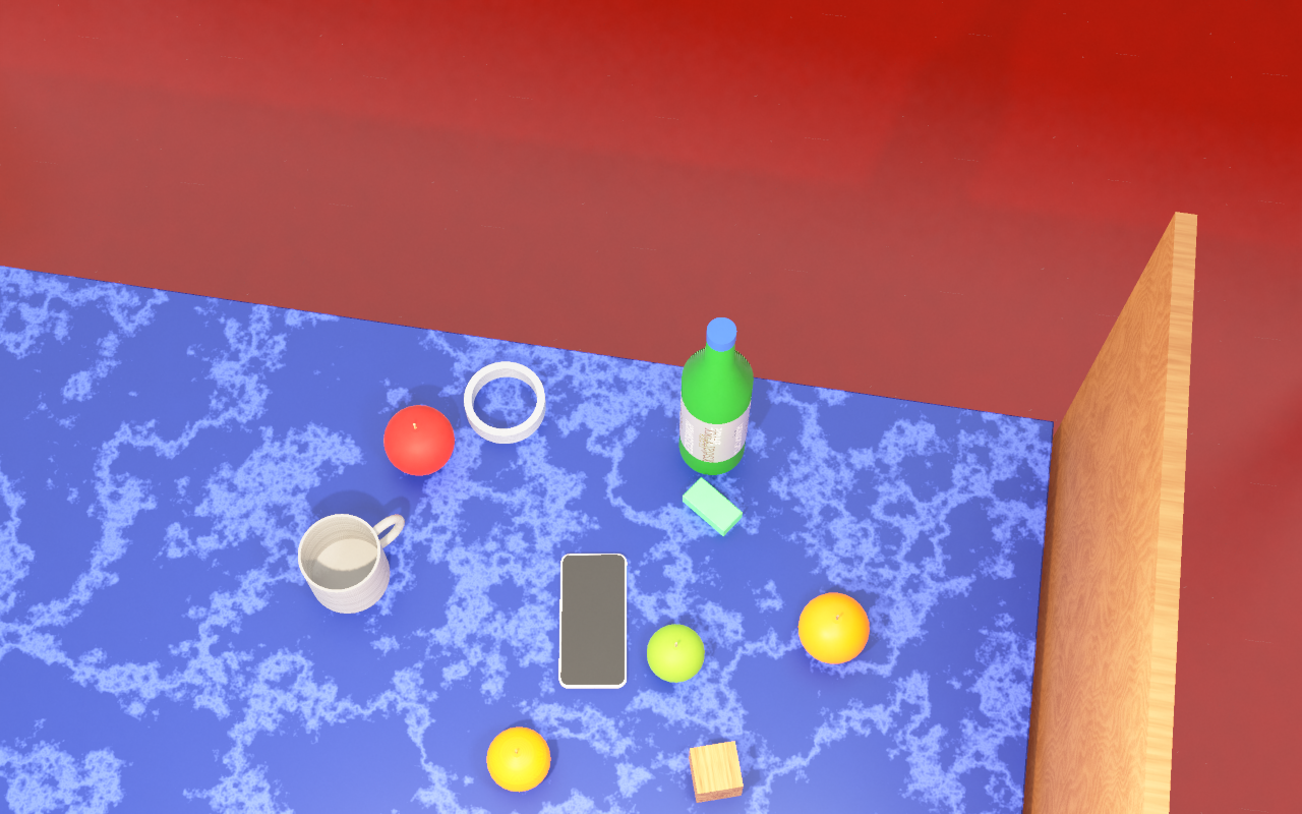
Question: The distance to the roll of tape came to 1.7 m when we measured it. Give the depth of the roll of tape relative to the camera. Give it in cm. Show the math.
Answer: Depth ≈ 170.0 cm, as given
Answer: 170.0 cm
